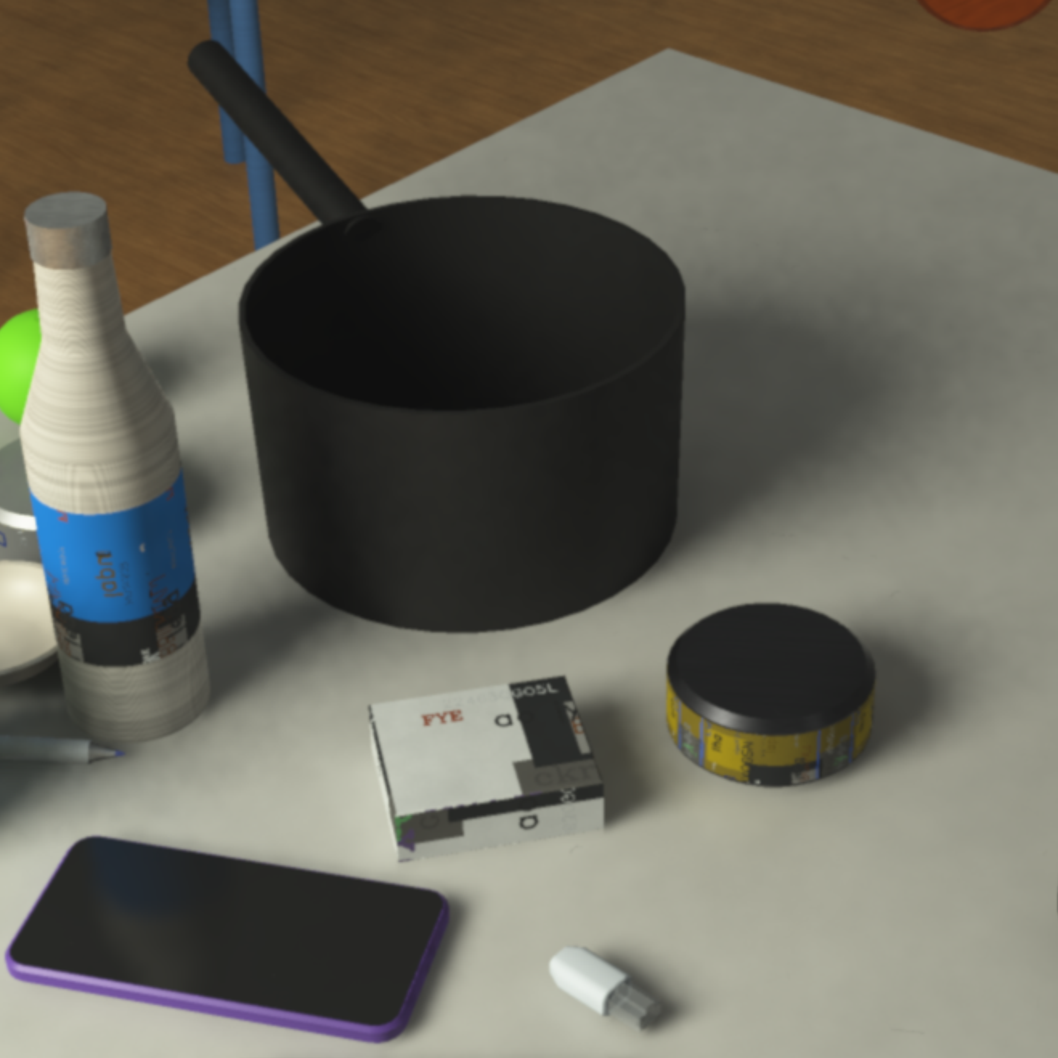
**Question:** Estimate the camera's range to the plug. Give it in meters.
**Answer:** Approximately 0.829m.

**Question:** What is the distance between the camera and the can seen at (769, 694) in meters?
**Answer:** Approximately 0.93m.

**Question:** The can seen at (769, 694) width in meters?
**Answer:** Approximately 0.083m.

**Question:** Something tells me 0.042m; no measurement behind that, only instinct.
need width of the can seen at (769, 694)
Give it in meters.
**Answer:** Approximately 0.083m.

